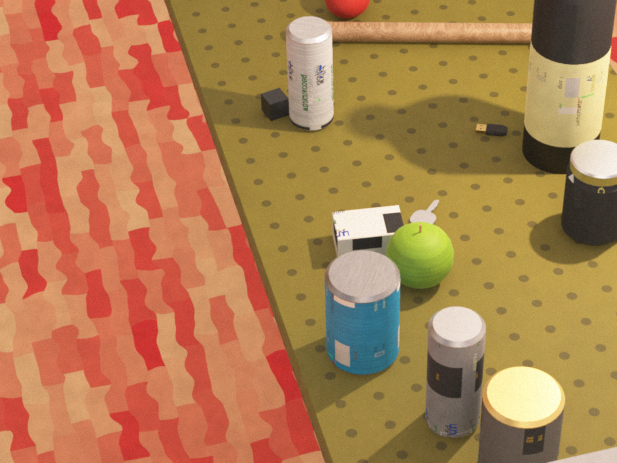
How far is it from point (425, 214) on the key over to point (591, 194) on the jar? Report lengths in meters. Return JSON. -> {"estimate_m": 0.19}
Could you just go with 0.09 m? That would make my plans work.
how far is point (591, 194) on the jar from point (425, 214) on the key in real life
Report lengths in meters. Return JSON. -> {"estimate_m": 0.19}
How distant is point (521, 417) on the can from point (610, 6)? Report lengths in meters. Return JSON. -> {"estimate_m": 0.51}
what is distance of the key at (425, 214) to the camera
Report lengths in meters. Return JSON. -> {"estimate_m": 1.78}
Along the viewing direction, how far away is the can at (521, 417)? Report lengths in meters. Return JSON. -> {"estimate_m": 1.41}
